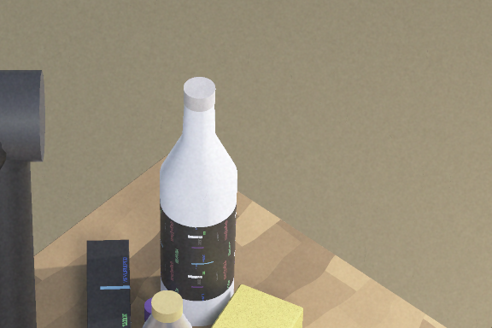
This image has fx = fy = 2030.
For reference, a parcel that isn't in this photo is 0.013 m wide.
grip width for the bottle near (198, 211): 0.07 m
